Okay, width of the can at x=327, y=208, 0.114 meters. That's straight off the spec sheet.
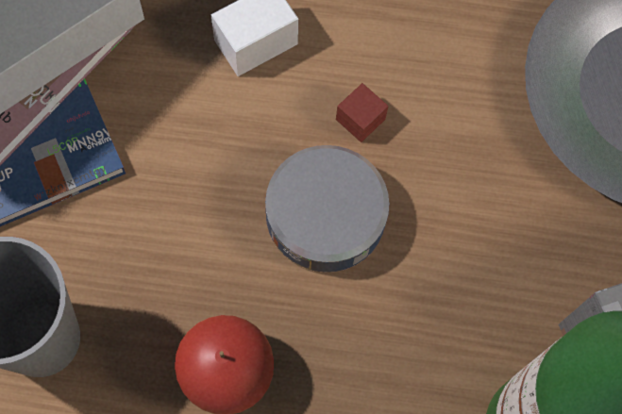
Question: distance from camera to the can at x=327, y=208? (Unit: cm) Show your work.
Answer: Physical size ≈ 11.4 cm (given)
Opposite edges: (266, 208), (388, 208)
Apparent size = 388 - 266 = 122 px
Focal length ≈ 1070 px
Distance = focal length · physical size / apparent size = 1070 · 11.4 / 122 = 100.0 cm
